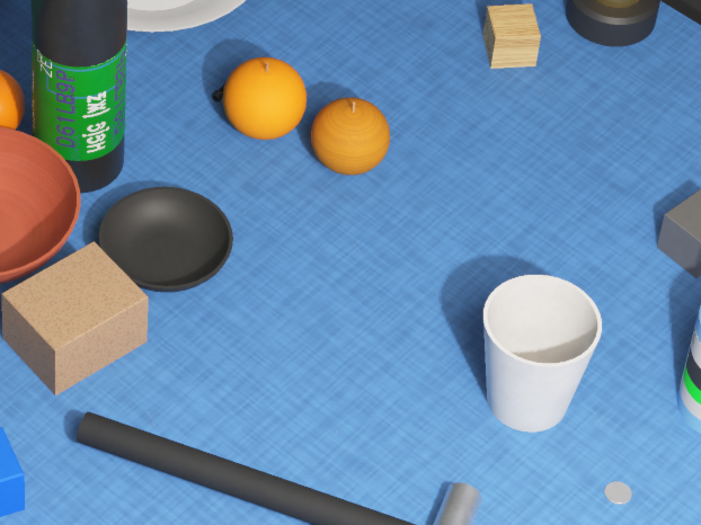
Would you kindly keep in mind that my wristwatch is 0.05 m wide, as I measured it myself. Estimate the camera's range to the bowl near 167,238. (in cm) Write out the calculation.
True size ≈ 9.7 cm
Opposite edges: (127, 195), (209, 277)
Apparent size = √((209 − 127)² + (277 − 195)²) = 116 px
Focal length ≈ 2850 px
Depth = focal length × true size ÷ apparent size = 2850 × 9.7 ÷ 116 = 238.3 cm
